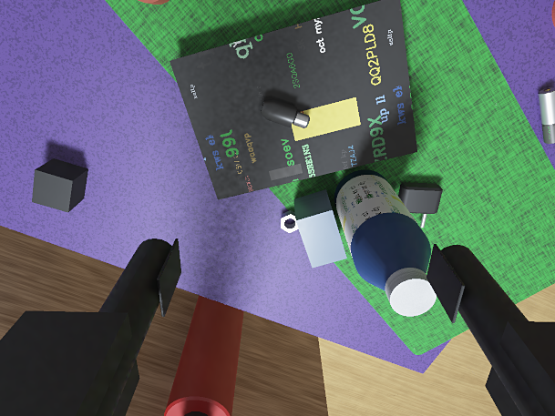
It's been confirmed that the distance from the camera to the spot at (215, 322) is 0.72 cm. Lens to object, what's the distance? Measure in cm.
0.72 cm can't be right. It looks like about 64.3 cm.
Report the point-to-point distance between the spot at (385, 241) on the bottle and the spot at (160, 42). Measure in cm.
Around 25.8 cm.
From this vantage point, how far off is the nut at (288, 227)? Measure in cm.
Depth: 42.4 cm.
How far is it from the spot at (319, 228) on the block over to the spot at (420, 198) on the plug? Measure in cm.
10.9 cm
